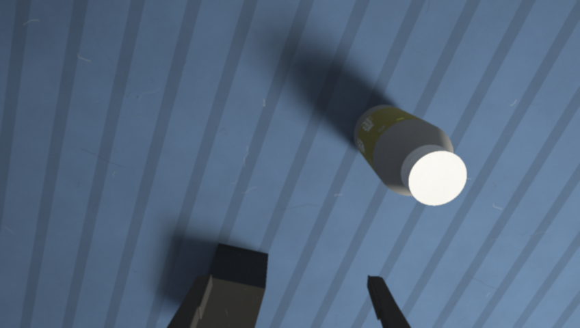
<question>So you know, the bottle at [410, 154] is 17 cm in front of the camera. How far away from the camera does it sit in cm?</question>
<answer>17 cm</answer>
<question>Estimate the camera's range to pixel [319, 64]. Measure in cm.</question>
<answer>23.8 cm</answer>
